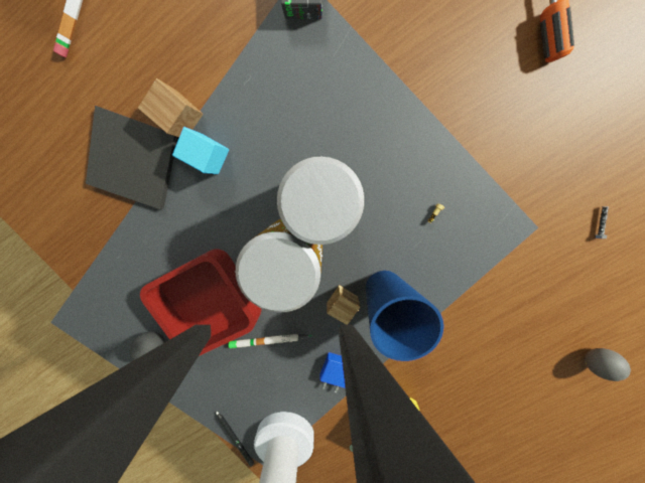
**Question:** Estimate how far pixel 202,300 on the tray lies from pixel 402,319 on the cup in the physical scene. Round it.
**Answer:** The direct distance between pixel 402,319 on the cup and pixel 202,300 on the tray works out to 0.26 m.

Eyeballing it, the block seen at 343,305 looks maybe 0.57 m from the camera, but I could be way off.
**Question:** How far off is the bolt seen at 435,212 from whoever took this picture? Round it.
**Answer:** The bolt seen at 435,212 has a depth from the camera of 0.29 m.

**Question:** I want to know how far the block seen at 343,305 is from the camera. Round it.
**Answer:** The camera is separated from the block seen at 343,305 by 0.3 m.

